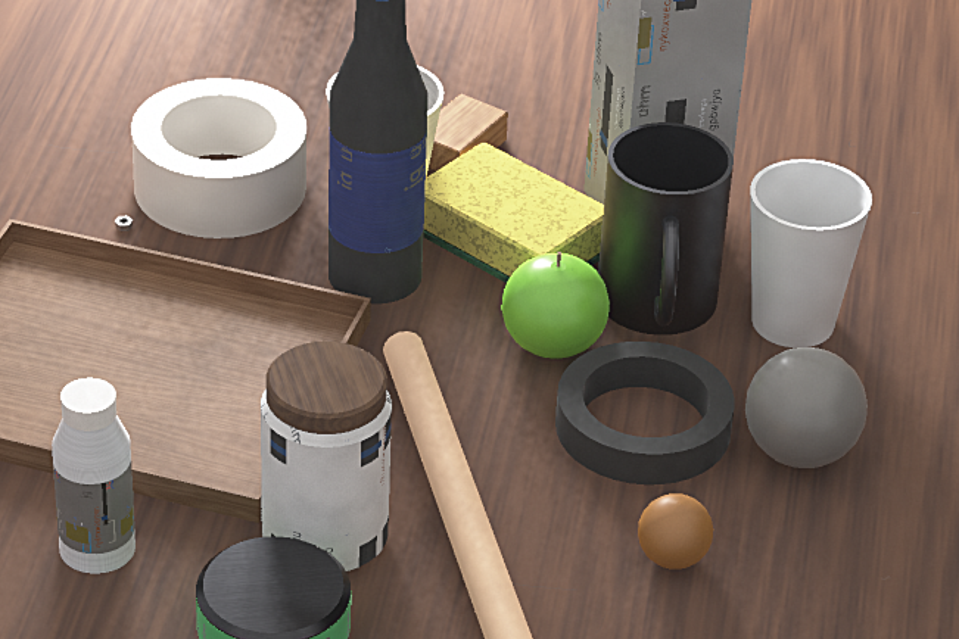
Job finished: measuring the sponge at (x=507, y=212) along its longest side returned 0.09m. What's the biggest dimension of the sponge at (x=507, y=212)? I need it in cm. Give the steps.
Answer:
Physical size ≈ 9.0 cm, as given
No estimate is needed, so the answer is 9.0 cm.
